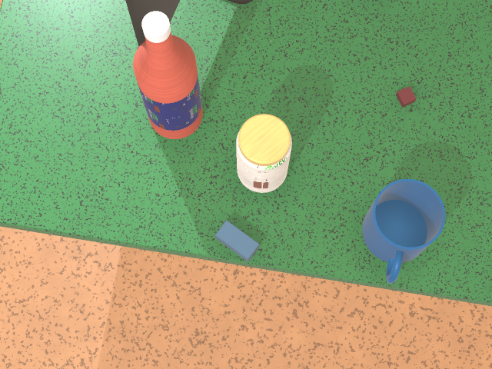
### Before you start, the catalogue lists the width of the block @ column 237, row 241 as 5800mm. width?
It looks closer to 28mm, so I'd double-check that 5800mm.

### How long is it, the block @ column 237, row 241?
Approximately 56mm

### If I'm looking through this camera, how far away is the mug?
Approximately 1237mm

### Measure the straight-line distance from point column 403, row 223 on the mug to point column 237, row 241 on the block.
Approximately 228mm

